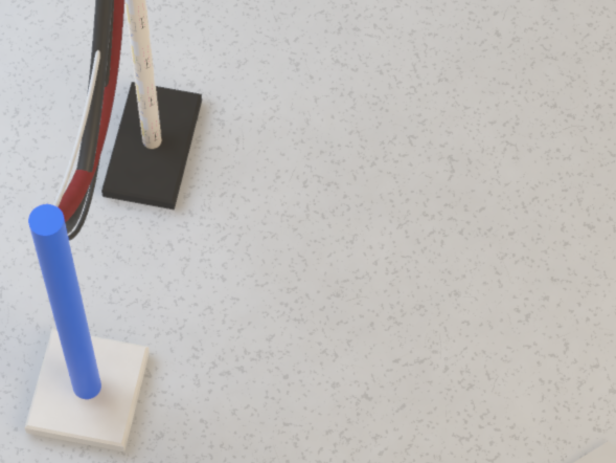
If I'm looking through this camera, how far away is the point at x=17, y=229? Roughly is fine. 5 feet
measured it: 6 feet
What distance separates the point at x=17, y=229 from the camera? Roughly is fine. 6 feet
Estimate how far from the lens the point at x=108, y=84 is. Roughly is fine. 5 feet
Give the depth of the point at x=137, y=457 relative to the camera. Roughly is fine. 6 feet
